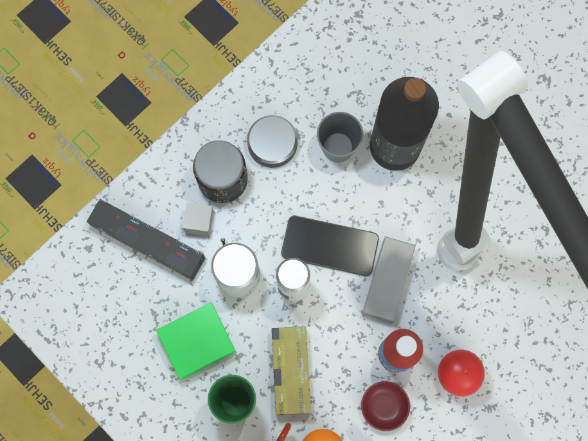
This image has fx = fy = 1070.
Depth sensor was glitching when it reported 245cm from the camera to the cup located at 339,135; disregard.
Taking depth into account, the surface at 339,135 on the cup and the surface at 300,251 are 21cm apart.
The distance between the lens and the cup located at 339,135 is 182cm.
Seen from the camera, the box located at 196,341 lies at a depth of 172cm.
